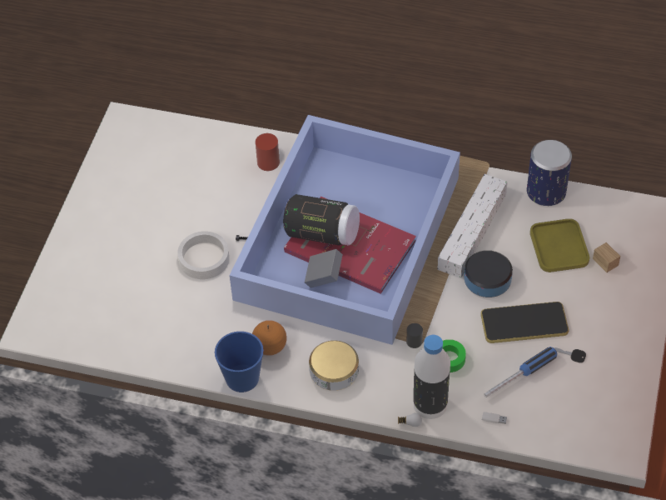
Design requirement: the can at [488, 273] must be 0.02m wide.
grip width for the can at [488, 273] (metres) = 0.08
